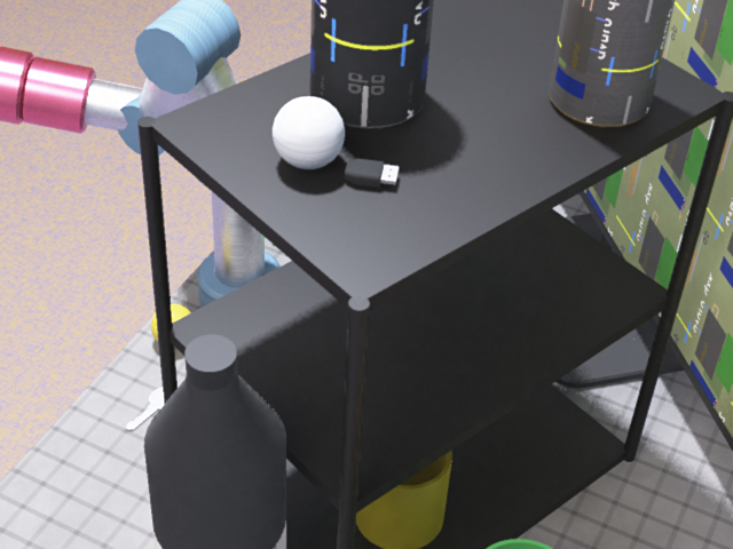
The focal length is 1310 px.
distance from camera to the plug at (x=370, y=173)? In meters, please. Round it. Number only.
0.77
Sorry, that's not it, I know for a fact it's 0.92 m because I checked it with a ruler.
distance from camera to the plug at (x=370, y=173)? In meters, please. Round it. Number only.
0.92
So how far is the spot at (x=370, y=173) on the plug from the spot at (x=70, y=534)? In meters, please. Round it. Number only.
0.53
